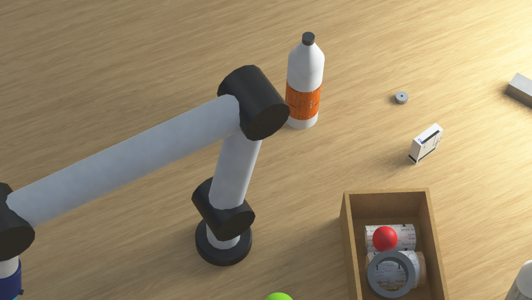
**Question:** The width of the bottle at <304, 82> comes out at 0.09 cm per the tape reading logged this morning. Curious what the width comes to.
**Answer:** It looks closer to 0.09m, so I'd double-check that 0.09 cm.

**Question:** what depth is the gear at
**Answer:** 2.53m

